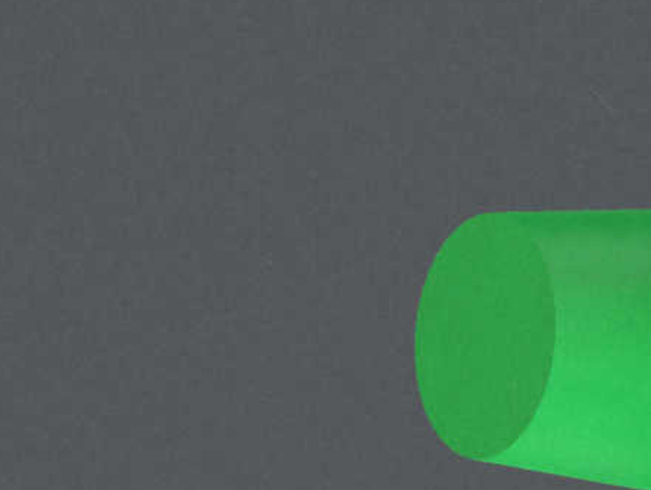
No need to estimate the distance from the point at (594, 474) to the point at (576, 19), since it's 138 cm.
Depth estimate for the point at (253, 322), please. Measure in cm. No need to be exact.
215 cm from the camera.

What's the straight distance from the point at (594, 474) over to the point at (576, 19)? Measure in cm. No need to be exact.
I get 138 cm.

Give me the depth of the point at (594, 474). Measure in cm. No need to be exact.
84 cm from the camera.

